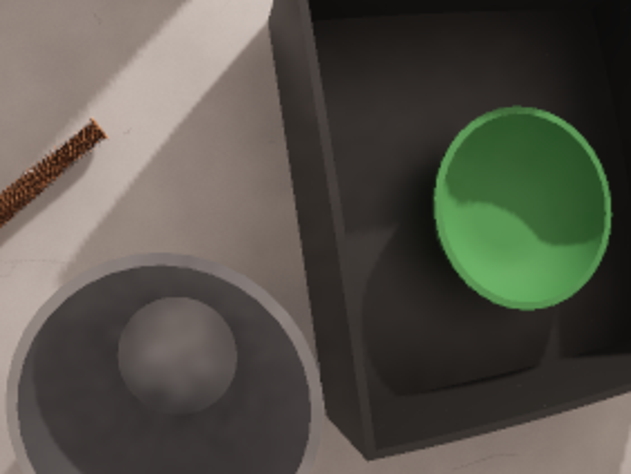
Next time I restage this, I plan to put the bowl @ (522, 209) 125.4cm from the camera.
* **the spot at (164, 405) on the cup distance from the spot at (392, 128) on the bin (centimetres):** 15
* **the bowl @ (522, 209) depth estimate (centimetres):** 28.5
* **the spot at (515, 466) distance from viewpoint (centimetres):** 28.6
